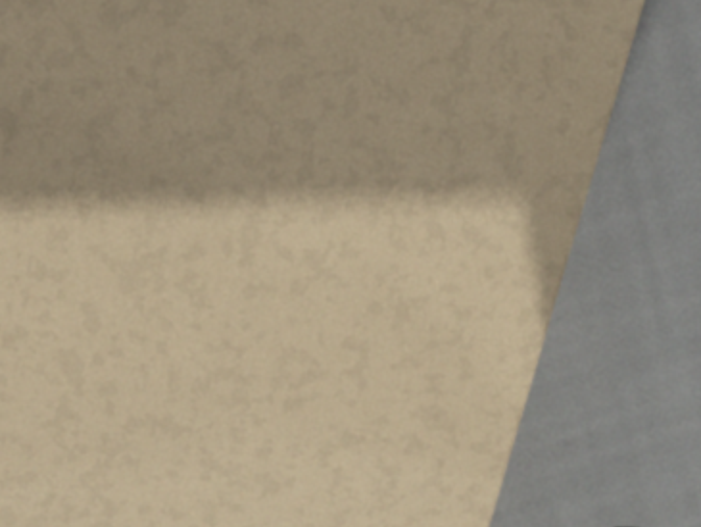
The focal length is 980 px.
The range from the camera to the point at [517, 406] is 13.7cm.
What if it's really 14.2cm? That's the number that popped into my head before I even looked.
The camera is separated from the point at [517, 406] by 13.7cm.
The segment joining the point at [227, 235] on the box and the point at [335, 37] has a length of 2.7cm.
